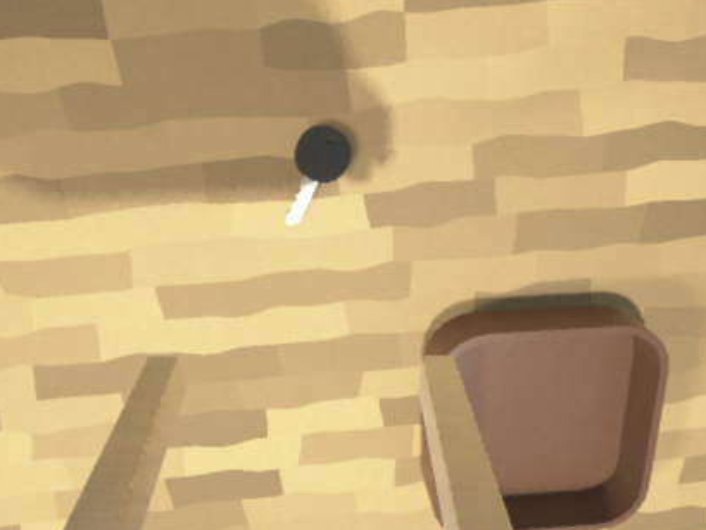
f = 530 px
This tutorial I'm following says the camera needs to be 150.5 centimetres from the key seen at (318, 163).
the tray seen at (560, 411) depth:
28.5 centimetres
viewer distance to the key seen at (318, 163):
23 centimetres
